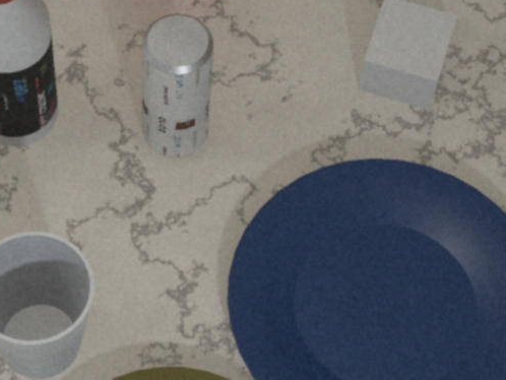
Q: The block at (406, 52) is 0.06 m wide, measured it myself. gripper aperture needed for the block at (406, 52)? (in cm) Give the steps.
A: Physical size ~ 6.0 cm (as stated)
No estimate is needed, so the answer is 6.0 cm.
